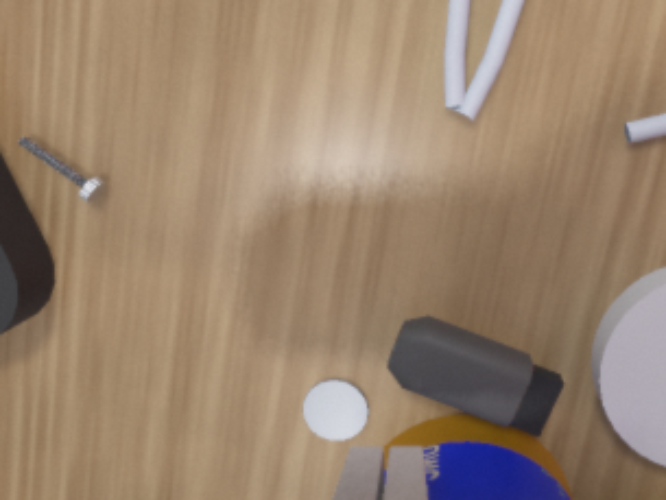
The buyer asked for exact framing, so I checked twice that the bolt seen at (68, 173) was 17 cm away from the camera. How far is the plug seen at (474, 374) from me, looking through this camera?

about 15.5 cm

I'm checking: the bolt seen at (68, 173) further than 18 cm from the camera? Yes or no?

no

